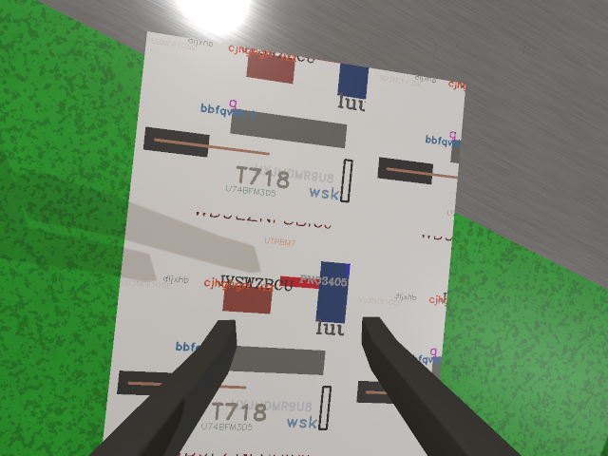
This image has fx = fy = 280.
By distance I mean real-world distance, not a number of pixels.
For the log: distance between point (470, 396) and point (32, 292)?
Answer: 286 millimeters
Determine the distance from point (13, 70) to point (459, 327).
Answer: 320 millimeters
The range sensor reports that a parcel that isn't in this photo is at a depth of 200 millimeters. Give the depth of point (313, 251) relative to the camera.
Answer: 182 millimeters
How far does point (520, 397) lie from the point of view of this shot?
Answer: 197 millimeters
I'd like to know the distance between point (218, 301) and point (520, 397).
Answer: 218 millimeters
